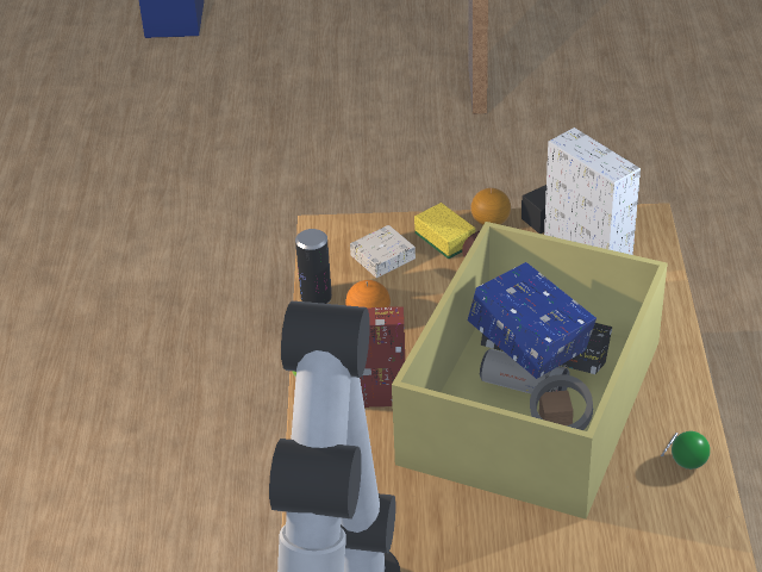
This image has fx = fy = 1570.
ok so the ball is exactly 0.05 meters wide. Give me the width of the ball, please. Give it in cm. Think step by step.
Real size: about 5.0 cm, as given
There's nothing to calculate: the width is 5.0 cm.
